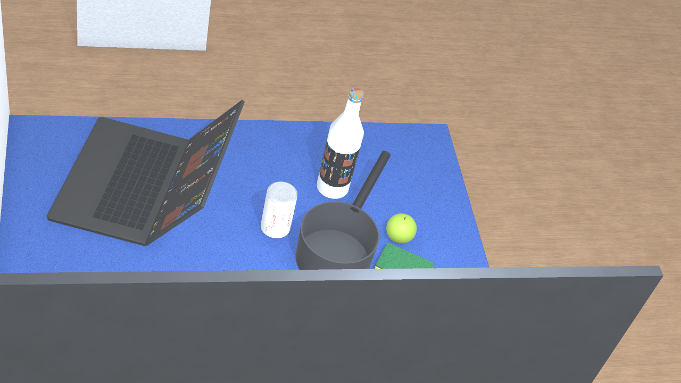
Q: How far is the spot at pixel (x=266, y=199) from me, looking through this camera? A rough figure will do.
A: It's 2.2 m away.
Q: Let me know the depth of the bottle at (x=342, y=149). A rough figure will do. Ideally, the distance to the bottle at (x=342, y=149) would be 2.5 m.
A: The depth is 2.3 m.
